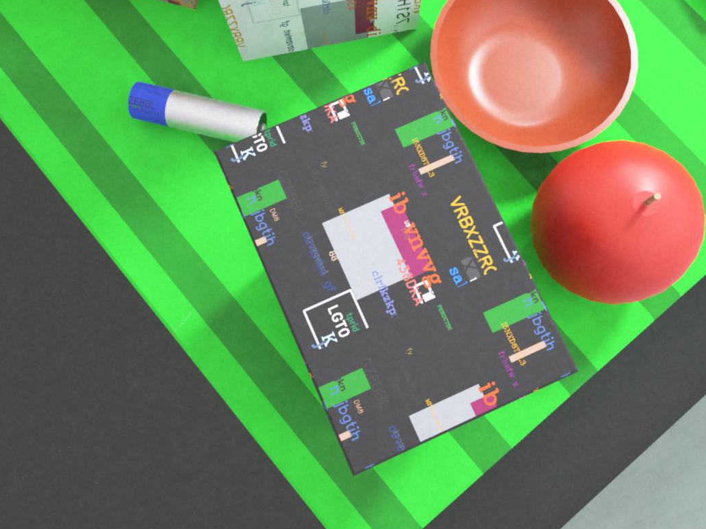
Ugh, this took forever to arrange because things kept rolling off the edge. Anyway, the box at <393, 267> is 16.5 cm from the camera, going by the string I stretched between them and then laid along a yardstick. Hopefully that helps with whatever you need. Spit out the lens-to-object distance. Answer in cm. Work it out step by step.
Depth ≈ 16.5 cm (as stated)
No estimate is needed, so the answer is 16.5 cm.
